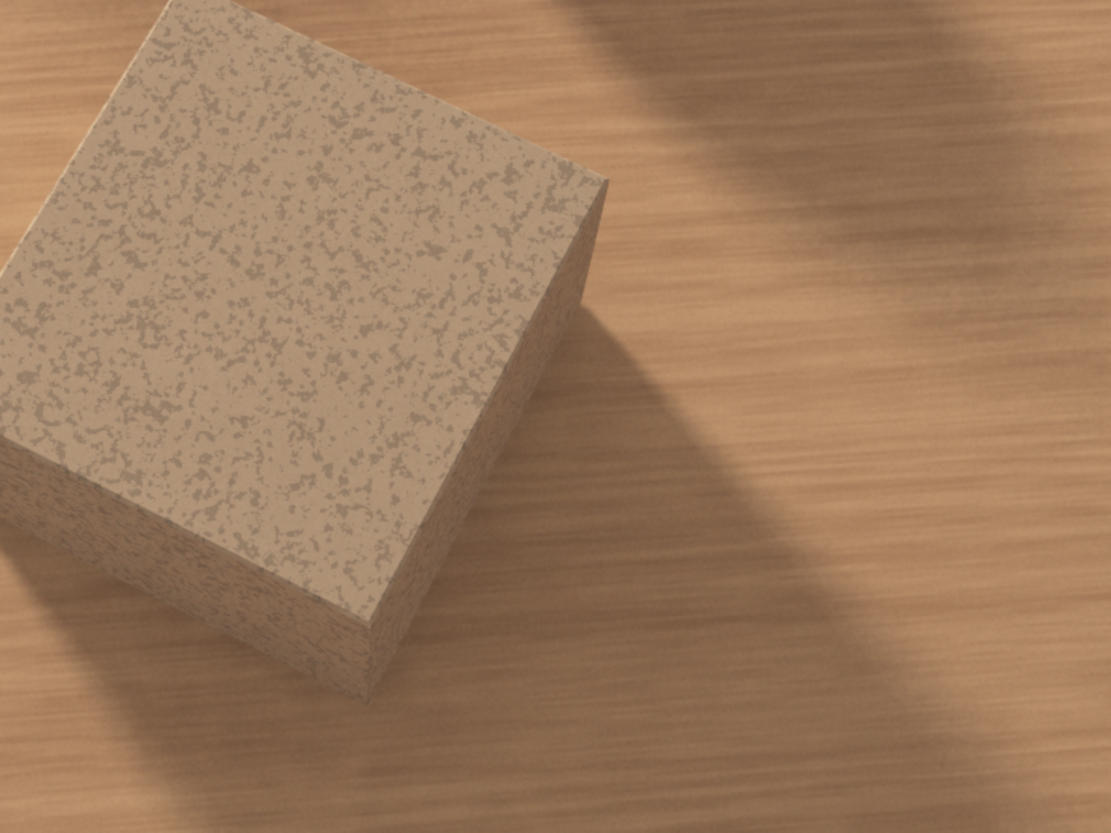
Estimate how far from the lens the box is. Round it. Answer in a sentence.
That's 52 centimetres.
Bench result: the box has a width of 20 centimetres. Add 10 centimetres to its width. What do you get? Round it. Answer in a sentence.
That comes to 30 centimetres.
